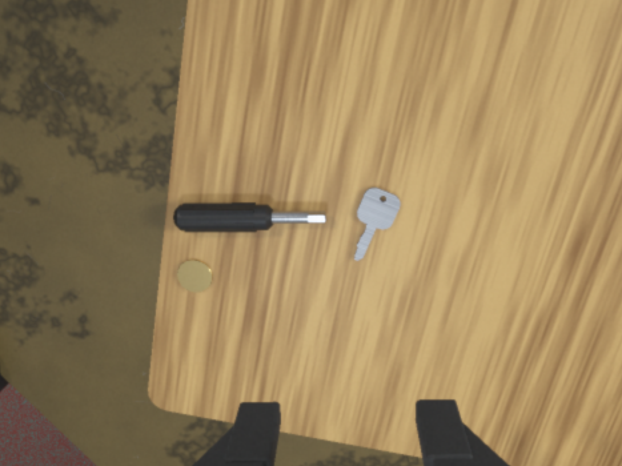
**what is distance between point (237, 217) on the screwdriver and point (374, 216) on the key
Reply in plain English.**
It's about 0.08 m.

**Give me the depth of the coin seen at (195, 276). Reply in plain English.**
Roughly 0.37 m from the viewpoint.

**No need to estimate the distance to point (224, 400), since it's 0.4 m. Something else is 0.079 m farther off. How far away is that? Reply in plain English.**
Going by the figure you gave, it's 0.479 m.

